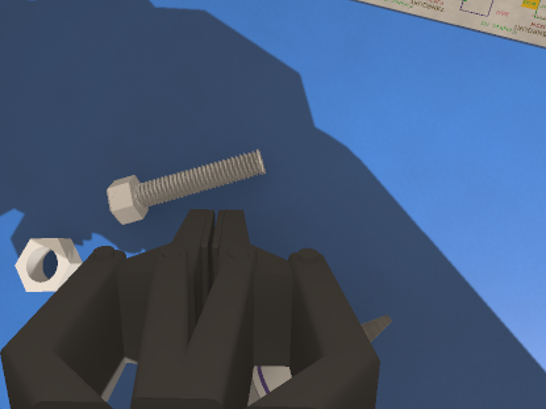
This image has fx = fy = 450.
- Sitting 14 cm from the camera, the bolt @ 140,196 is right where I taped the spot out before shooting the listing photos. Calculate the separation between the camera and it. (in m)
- 0.14 m
